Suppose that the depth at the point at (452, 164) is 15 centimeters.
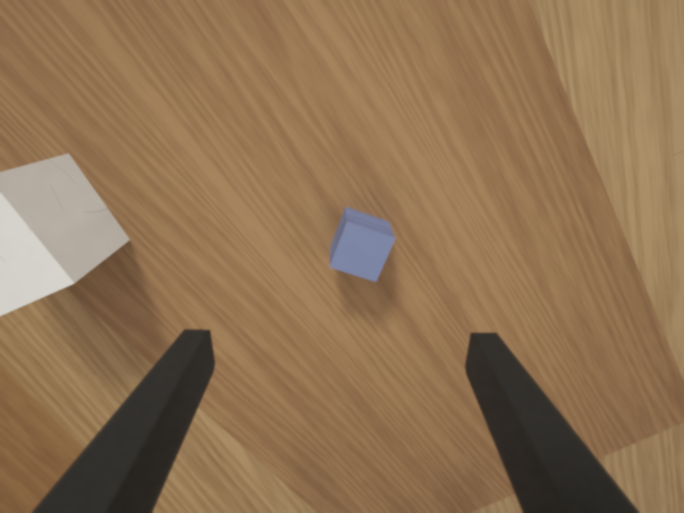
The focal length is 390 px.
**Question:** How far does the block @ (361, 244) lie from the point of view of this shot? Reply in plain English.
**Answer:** 14.2 centimeters from the camera.

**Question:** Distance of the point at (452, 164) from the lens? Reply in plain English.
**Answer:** That's given as 15 centimeters.

